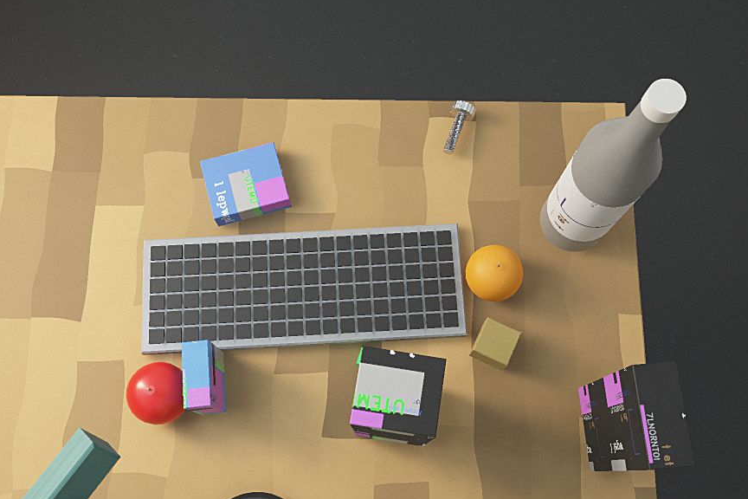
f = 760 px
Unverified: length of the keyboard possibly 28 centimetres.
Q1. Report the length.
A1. 35.6 centimetres

